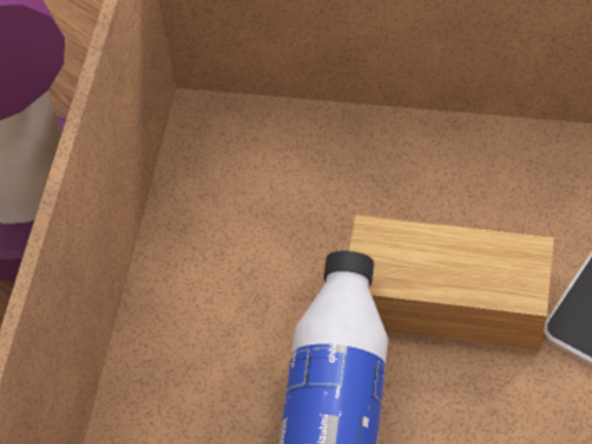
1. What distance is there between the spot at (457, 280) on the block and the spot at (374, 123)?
0.17 m.
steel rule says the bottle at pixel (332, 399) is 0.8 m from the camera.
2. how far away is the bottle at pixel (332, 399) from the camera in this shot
0.8 m.
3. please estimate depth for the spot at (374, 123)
1 m.
